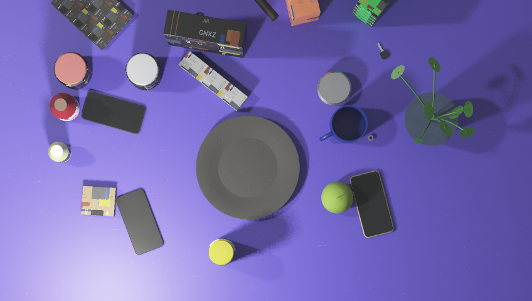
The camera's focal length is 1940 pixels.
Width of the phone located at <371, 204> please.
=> 0.07 metres
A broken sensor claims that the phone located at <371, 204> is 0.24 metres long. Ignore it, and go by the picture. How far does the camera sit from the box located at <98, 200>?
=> 4.83 metres
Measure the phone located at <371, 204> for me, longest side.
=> 0.16 metres
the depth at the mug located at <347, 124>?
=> 4.86 metres
